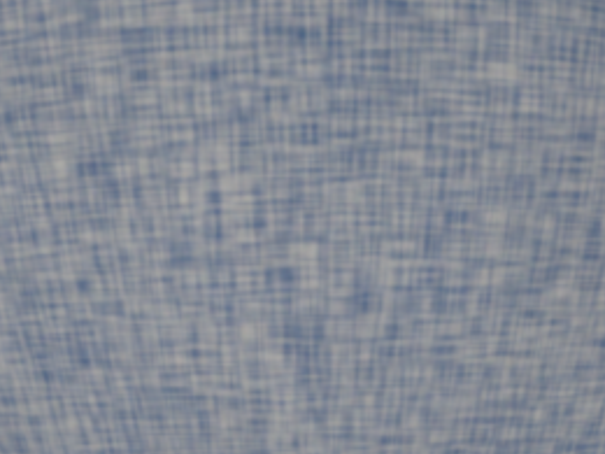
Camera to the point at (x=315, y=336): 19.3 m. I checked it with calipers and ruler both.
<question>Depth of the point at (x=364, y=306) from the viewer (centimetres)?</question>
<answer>Approximately 19 cm.</answer>
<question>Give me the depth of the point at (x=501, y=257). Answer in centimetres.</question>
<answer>Approximately 18.5 cm.</answer>
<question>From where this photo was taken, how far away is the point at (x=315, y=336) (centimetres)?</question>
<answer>That 19.3 m doesn't fit this picture. I'd estimate 19.3 cm.</answer>
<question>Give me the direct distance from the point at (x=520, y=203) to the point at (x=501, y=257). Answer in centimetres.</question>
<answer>Approximately 1.7 cm.</answer>
